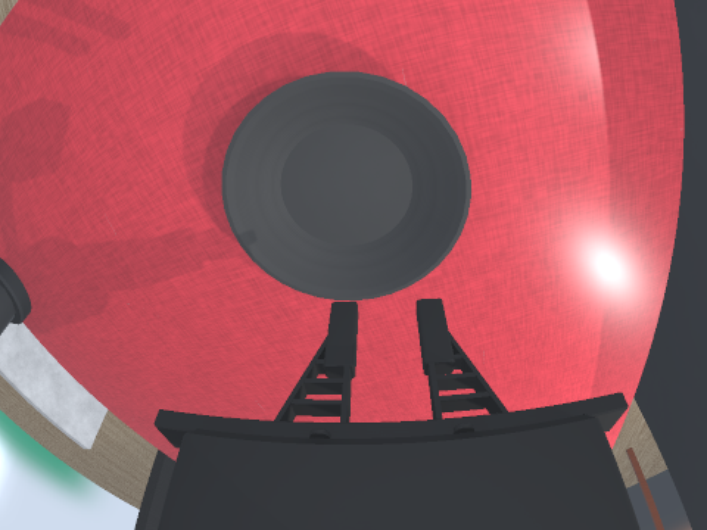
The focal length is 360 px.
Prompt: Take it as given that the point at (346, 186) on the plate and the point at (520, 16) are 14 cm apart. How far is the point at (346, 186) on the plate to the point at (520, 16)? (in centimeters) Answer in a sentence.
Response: The point at (346, 186) on the plate and the point at (520, 16) are 14 cm apart.

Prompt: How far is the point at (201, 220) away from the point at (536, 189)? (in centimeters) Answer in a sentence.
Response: The distance from the point at (201, 220) to the point at (536, 189) is 22 cm.

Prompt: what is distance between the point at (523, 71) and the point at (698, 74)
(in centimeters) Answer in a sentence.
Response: The vector from the point at (523, 71) to the point at (698, 74) has a length of 43 cm.

